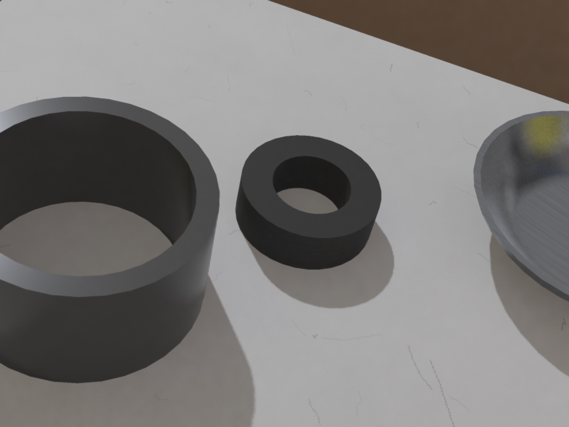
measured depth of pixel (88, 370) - 31.8 cm
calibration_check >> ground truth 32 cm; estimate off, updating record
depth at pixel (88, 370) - 32 cm
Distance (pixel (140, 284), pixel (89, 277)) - 1.6 cm
